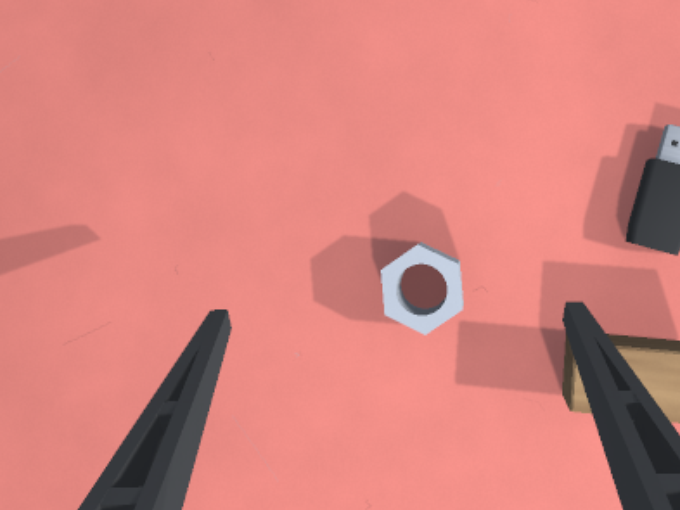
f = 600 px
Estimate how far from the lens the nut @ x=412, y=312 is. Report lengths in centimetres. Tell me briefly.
It's roughly 19.9cm from the lens.

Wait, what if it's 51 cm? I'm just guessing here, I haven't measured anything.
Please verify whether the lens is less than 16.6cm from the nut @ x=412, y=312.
Nope

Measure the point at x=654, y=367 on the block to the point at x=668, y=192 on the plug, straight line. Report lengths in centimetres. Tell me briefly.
roughly 5.5cm

